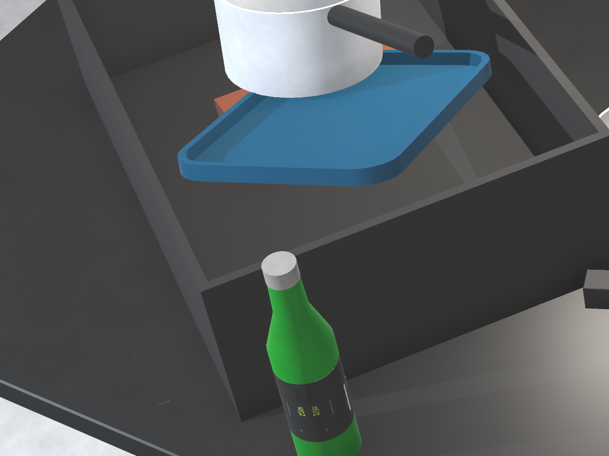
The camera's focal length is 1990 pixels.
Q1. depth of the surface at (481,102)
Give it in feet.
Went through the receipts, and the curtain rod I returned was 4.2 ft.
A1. 7 ft

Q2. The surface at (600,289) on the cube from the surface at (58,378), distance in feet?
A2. 1.8 ft

